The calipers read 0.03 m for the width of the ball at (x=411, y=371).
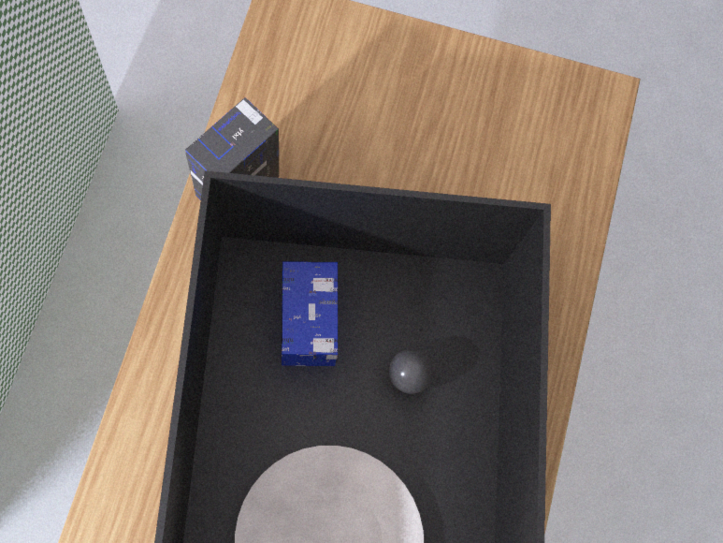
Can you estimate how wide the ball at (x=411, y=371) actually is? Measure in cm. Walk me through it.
Real span ~ 3.0 cm (given)
So the width is 3.0 cm.
